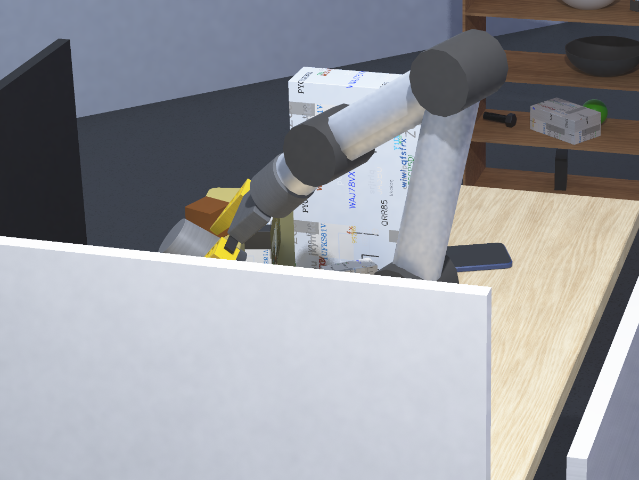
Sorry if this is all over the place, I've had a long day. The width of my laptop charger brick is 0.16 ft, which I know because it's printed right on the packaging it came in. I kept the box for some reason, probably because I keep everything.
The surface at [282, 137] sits 17.6 ft from the camera.
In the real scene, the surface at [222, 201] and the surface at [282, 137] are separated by 8.2 ft, point to point.
